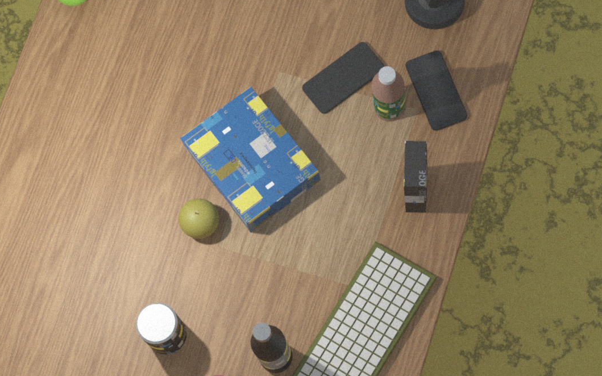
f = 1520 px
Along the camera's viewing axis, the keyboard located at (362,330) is 271 cm out.
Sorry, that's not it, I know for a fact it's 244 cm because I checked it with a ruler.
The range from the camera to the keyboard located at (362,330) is 244 cm.
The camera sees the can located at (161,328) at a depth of 238 cm.
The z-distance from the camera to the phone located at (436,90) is 256 cm.
